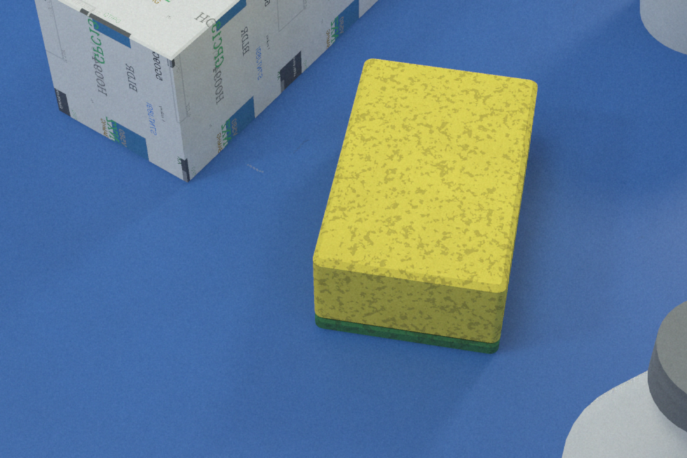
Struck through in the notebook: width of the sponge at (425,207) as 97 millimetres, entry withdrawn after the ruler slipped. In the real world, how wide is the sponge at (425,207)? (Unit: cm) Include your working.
Distance from the camera: about 53.2 cm
Endpoints: (331, 189), (518, 218)
Span in the image = sqrt((518 - 331)^2 + (218 - 189)^2) = 189 px
Focal length: about 1480 px
Real span = distance from the camera * span in the image / focal length = 53.2 * 189 / 1480 = 6.8 cm
